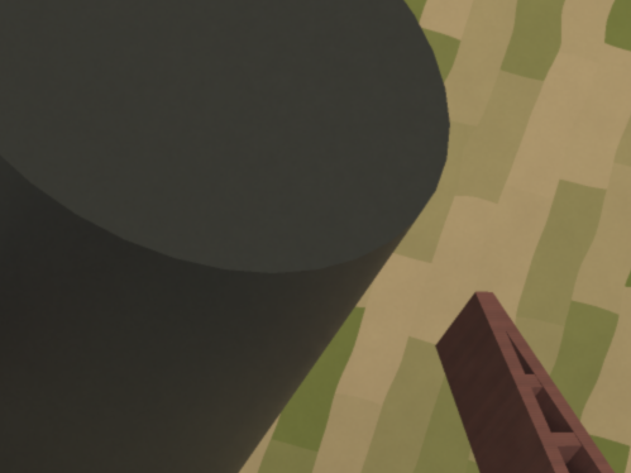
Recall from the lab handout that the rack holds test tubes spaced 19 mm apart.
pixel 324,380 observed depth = 532 mm
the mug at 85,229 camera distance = 357 mm
